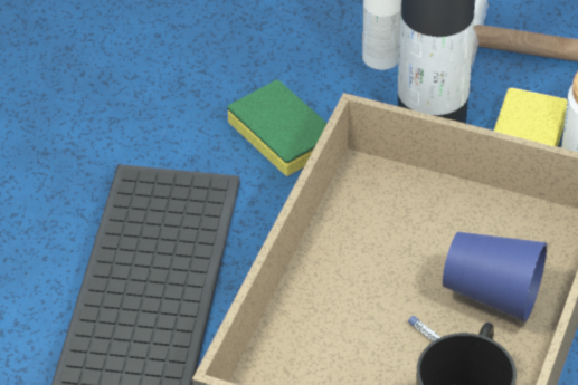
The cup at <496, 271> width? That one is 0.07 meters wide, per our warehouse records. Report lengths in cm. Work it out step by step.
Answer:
Actual span = 7.0 cm (as stated)
Answer: 7.0 cm
